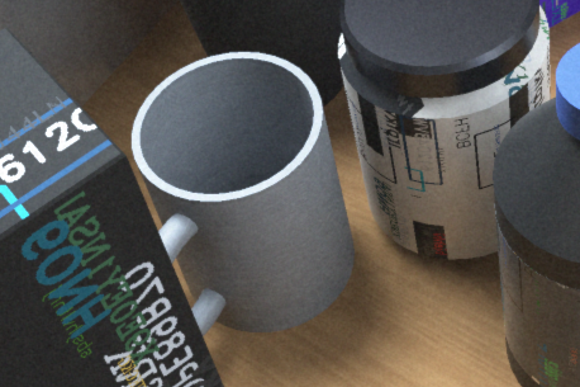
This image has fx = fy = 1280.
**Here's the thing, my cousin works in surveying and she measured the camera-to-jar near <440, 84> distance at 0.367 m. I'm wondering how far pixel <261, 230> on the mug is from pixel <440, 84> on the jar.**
0.069 m

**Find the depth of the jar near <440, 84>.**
The camera is 0.367 m from the jar near <440, 84>.

